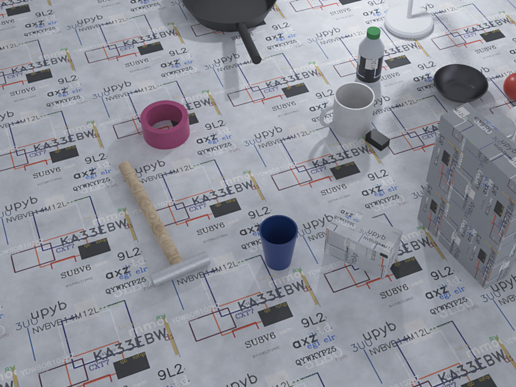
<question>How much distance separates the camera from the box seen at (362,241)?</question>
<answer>Approx. 4.5 ft.</answer>
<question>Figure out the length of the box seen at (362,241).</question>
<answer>Approx. 0.5 ft.</answer>
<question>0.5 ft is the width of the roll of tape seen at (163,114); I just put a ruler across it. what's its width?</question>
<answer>0.5 ft.</answer>
